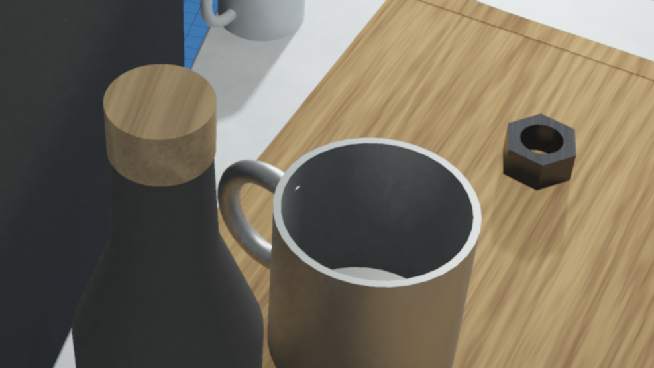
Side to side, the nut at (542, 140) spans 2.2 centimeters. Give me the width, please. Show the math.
Real size ≈ 2.2 cm (from the question)
So the width is 2.2 cm.
